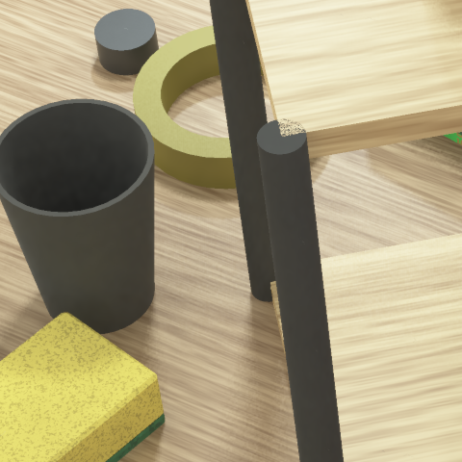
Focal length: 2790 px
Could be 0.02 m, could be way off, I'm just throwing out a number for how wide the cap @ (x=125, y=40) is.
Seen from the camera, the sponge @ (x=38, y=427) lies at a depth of 1.37 m.
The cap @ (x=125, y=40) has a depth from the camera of 1.57 m.
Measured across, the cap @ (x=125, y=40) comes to 0.03 m.
